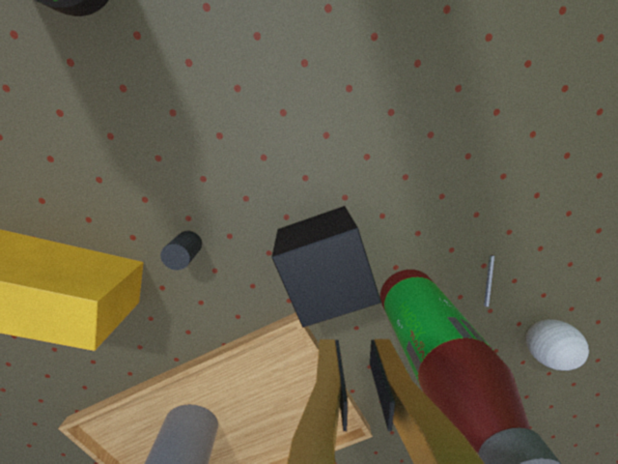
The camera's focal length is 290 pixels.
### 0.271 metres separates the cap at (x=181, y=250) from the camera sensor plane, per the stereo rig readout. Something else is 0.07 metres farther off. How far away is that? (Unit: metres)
0.341 metres

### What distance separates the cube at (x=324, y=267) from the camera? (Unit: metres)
0.241 metres

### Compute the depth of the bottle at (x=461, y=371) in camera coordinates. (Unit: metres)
0.198 metres

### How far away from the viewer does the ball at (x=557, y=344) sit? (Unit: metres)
0.315 metres

